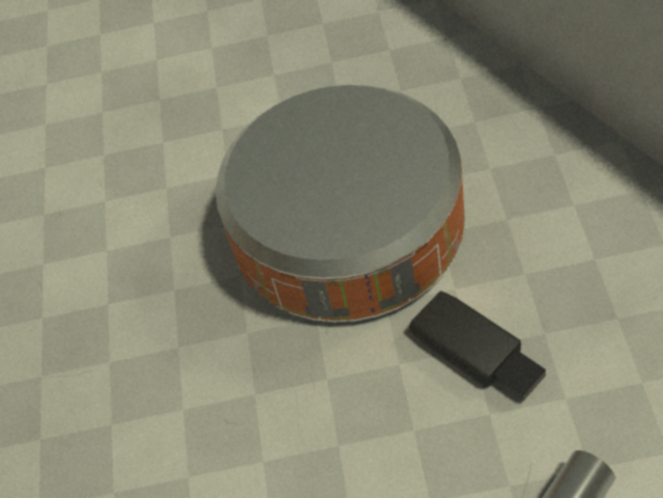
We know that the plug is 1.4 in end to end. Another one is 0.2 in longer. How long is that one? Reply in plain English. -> Going by the figure you gave, it's 1.6 in.
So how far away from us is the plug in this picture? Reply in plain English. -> That's 10.4 in.
